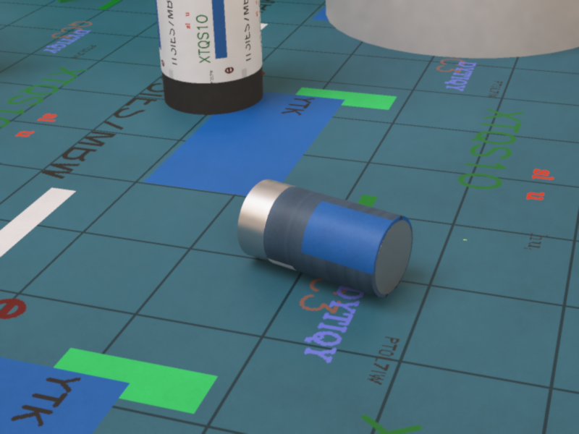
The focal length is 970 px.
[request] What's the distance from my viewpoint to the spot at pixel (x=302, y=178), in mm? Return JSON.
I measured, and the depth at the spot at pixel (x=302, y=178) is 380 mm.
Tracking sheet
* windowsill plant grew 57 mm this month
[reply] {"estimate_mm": 380}
